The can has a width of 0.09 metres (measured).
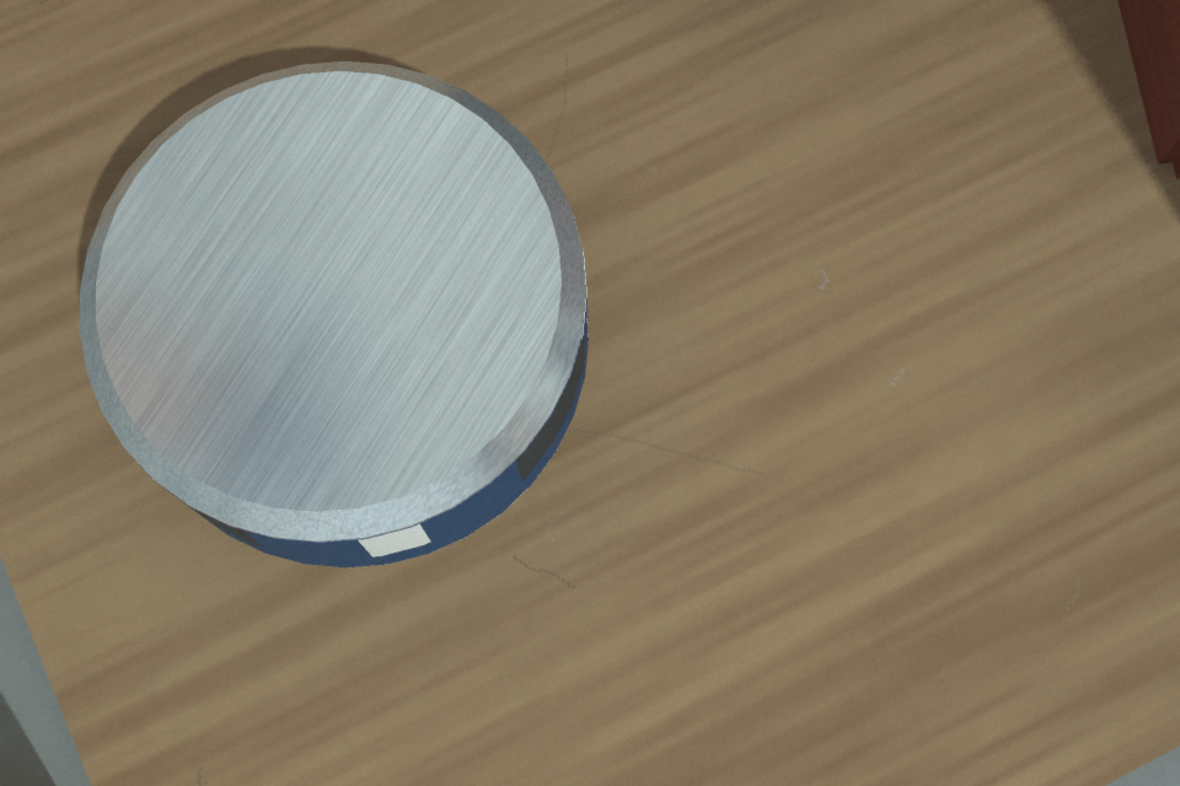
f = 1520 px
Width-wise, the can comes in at 0.09 metres.
